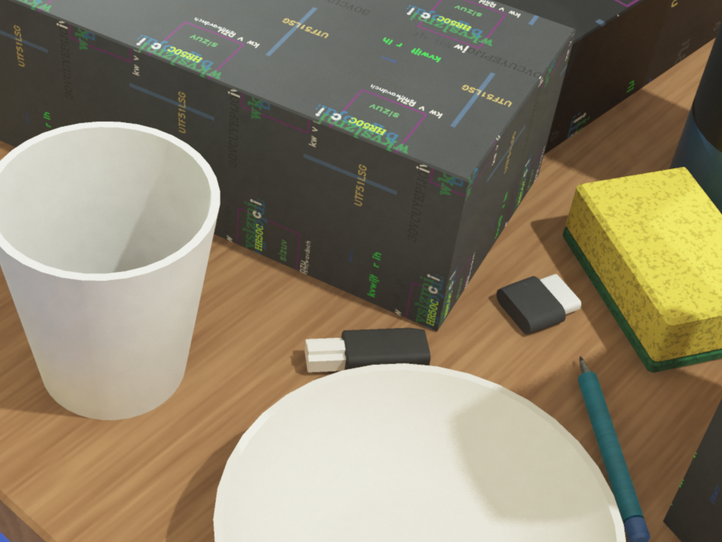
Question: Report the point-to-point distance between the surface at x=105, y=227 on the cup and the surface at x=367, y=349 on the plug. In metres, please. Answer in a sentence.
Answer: The Euclidean distance from the surface at x=105, y=227 on the cup to the surface at x=367, y=349 on the plug measures 0.113m.

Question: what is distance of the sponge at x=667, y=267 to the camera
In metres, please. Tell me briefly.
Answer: The camera is separated from the sponge at x=667, y=267 by 0.516m.

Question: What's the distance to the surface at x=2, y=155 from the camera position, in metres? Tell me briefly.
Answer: Measured from the camera, the surface at x=2, y=155 is 0.573m away.

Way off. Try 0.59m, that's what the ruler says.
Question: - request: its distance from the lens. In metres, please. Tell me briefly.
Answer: The surface at x=2, y=155 sits 0.59m from the camera.

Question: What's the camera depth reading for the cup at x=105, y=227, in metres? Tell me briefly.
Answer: The depth at the cup at x=105, y=227 is 0.497m.

